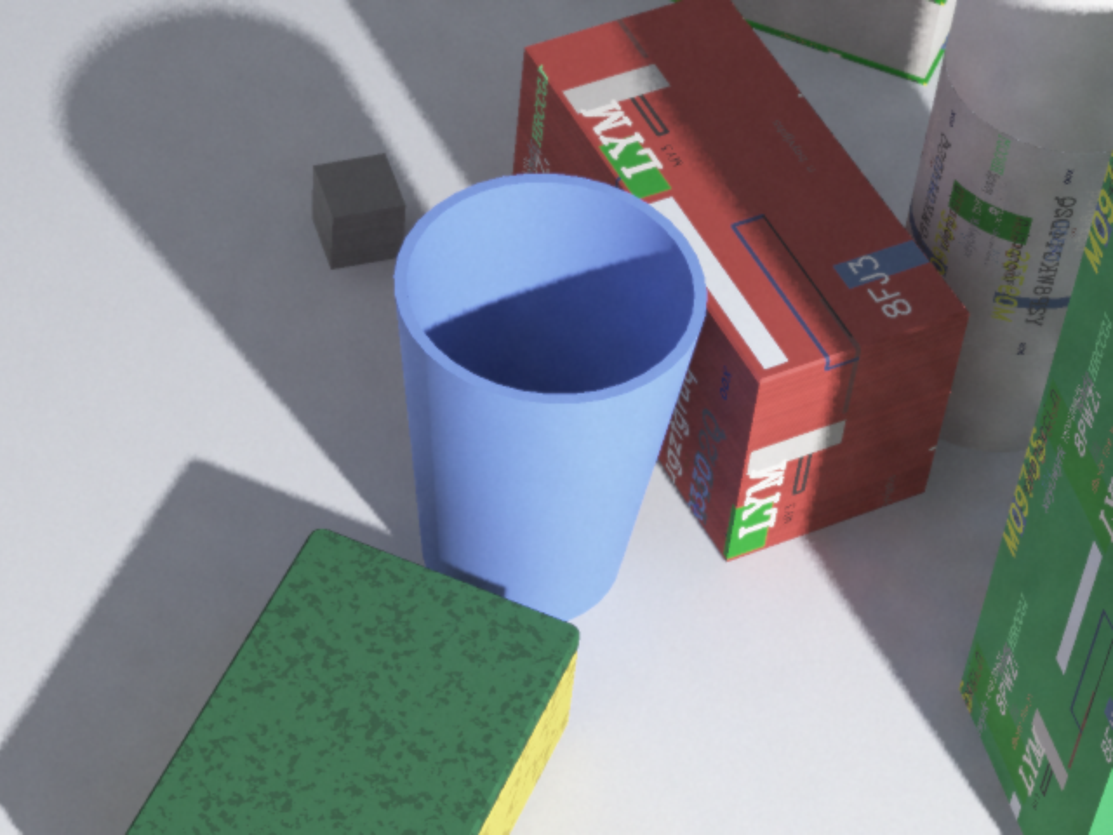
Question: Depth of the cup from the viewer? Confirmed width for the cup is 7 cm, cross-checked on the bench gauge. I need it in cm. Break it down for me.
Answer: Physical span ~ 7.0 cm (given)
Edge pixels: (401, 340), (665, 429)
Apparent span = sqrt((665 - 401)**2 + (429 - 340)**2) = 279 px
Focal length ~ 3360 px
Distance from the camera = focal length * physical span / apparent span = 3360 * 7.0 / 279 = 84.3 cm
